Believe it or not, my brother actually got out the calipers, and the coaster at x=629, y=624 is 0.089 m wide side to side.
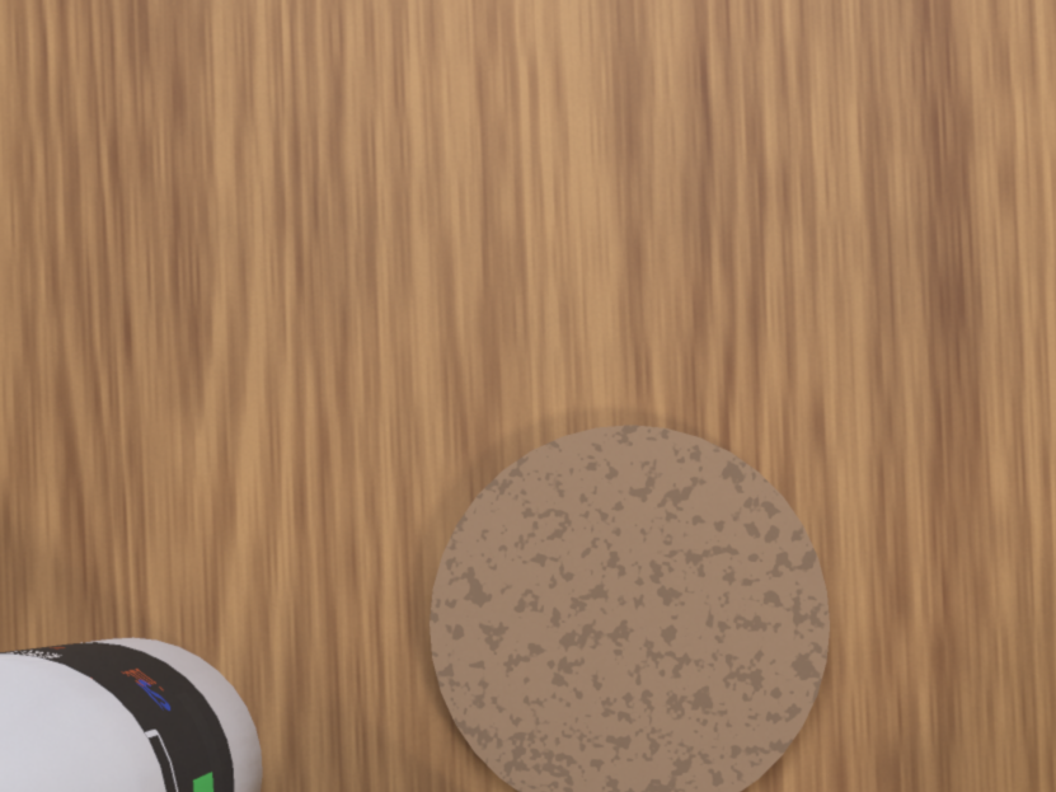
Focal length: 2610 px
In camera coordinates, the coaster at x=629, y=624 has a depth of 0.584 m.
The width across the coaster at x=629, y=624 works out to 0.089 m.
